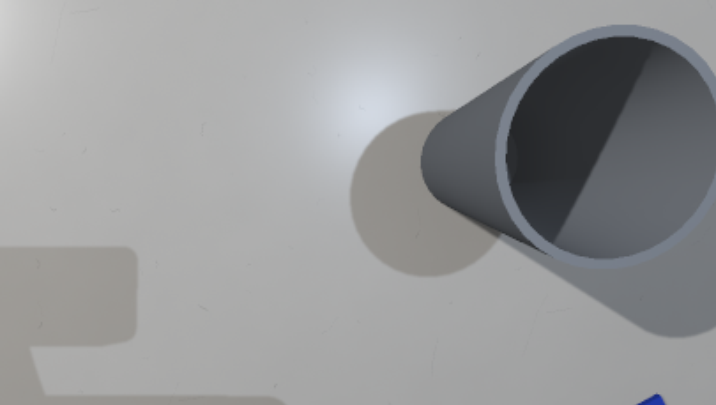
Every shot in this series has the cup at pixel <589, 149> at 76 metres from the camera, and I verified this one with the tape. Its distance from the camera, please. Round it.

It looks closer to 0.24 metres, so I'd double-check that 76 metres.

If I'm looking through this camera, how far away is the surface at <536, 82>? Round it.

About 0.23 metres

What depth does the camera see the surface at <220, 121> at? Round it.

About 0.27 metres

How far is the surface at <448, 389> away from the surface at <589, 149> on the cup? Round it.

About 0.13 metres

